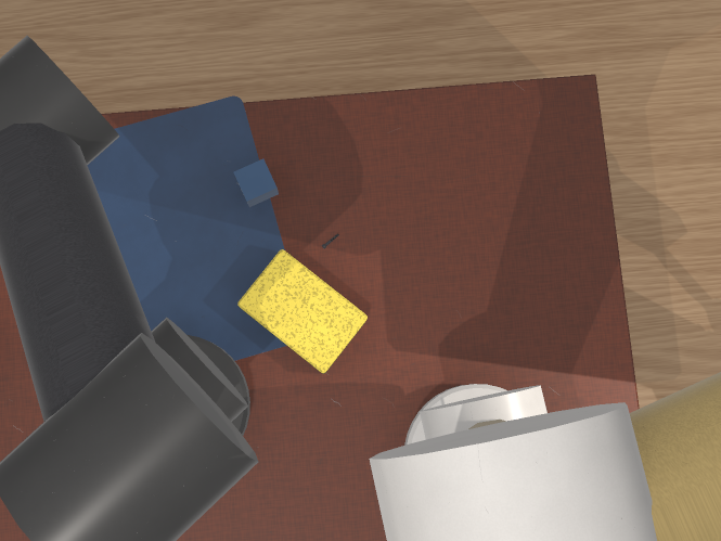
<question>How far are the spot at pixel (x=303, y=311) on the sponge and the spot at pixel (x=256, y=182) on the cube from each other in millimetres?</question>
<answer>138 mm</answer>
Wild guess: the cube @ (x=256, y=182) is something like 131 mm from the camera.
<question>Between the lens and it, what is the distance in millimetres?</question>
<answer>1053 mm</answer>
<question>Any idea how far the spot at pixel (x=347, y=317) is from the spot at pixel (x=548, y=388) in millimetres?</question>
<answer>216 mm</answer>
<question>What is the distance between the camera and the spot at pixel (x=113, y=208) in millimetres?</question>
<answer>1079 mm</answer>
